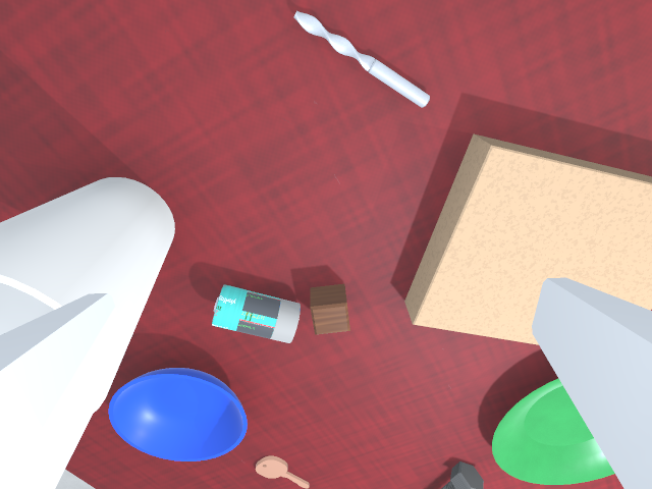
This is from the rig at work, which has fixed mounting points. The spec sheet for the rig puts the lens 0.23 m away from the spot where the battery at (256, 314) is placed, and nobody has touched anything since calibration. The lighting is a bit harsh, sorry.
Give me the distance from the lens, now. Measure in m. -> 0.23
